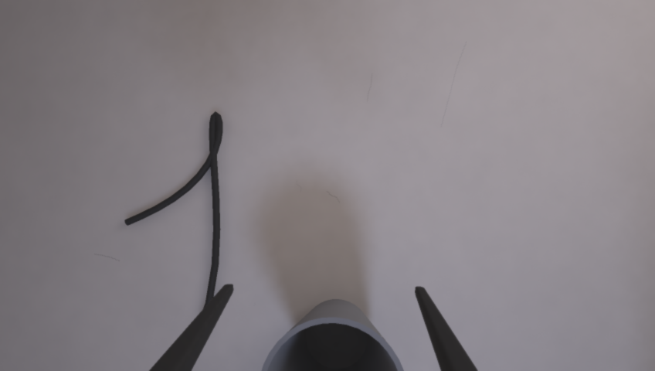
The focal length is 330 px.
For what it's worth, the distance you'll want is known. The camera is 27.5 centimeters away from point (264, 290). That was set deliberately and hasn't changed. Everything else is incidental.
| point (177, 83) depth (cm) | 29.9 |
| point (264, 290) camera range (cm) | 27.5 |
